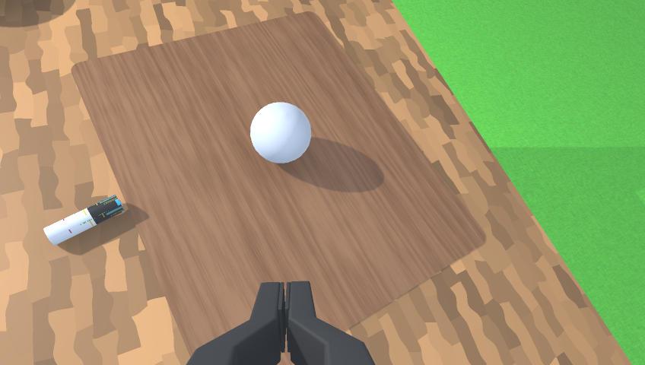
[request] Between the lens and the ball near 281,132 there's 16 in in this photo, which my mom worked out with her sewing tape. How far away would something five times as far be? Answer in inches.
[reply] 80 in
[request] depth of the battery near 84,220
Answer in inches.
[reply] 14.5 in
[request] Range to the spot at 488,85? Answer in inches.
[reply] 76.1 in
